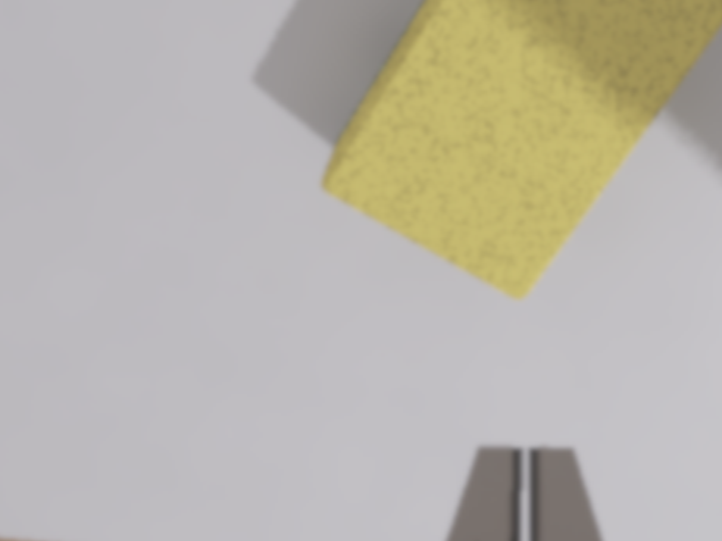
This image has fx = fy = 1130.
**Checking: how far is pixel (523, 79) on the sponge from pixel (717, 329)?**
113 mm

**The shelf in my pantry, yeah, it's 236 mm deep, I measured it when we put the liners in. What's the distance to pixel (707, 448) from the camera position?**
359 mm

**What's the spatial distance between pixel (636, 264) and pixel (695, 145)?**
41 mm

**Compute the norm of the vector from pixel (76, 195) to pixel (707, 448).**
210 mm

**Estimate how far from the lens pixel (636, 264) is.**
334 mm

